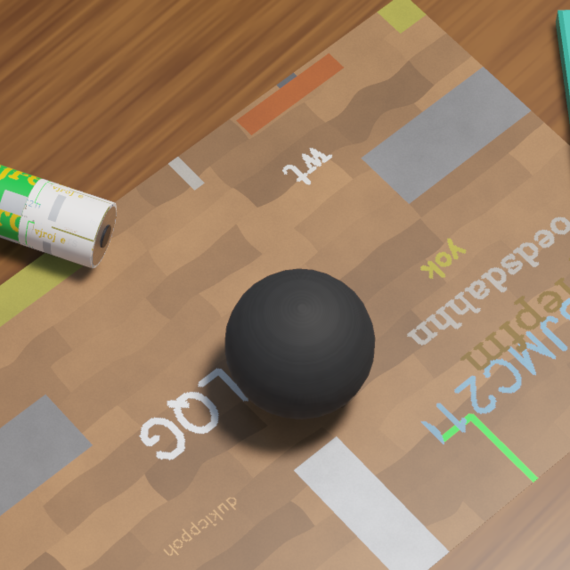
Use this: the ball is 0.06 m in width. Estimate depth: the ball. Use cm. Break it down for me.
Real span = 6.0 cm (from the question)
Edge pixels: (224, 343), (374, 343)
Span in the image = 374 − 224 = 150 px
Focal length ≈ 2550 px
Distance = focal length × real span / span in the image = 2550 × 6.0 / 150 = 102.0 cm
